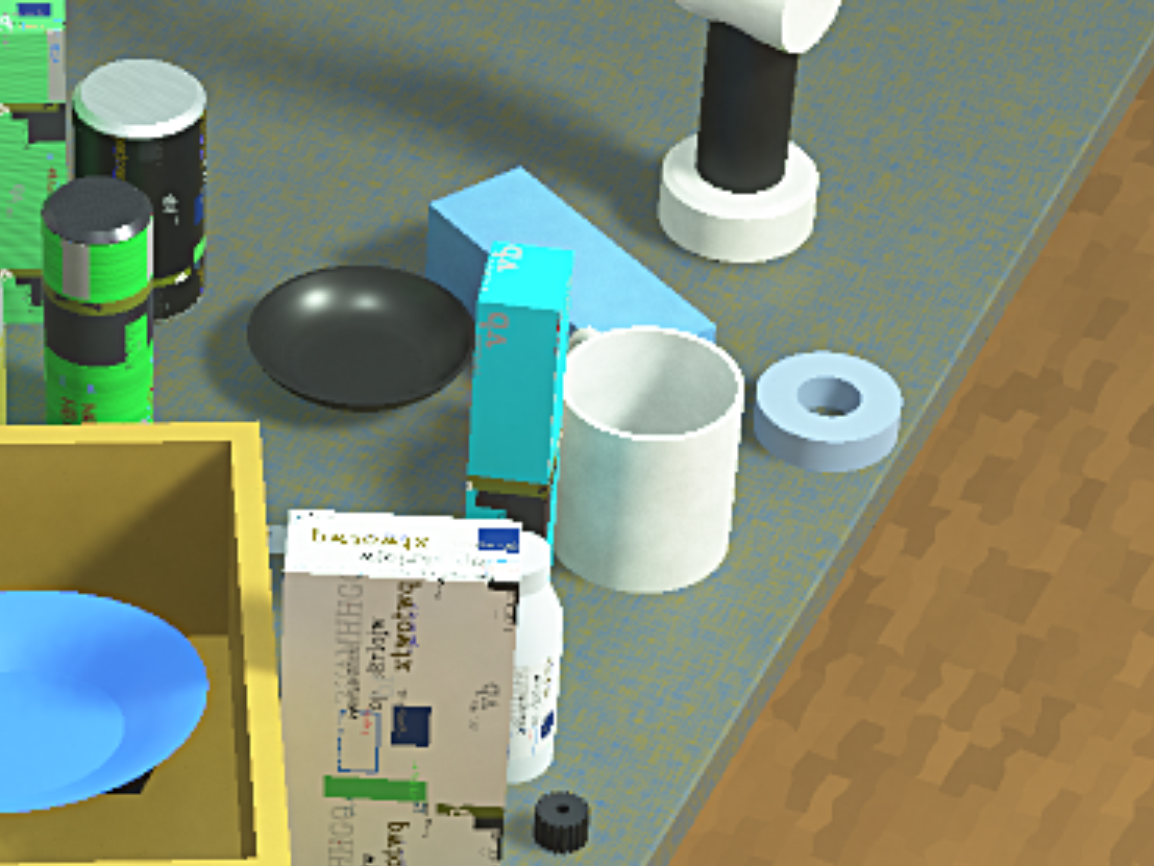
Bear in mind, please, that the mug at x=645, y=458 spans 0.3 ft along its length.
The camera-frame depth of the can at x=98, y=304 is 5.3 ft.
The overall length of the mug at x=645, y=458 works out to 0.3 ft.
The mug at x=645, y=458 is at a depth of 5.2 ft.
